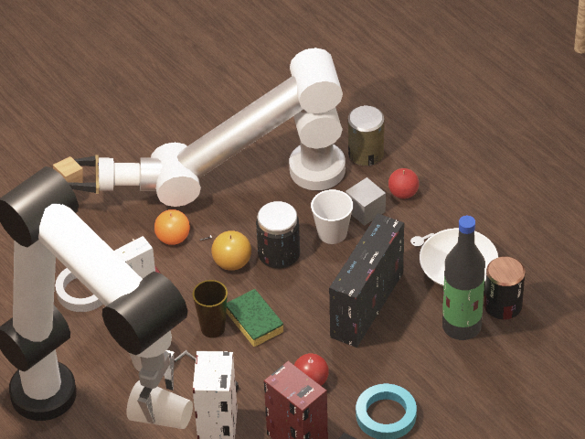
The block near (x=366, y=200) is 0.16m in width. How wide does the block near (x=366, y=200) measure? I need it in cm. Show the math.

Real span ~ 16.0 cm, as given
So the width is 16.0 cm.
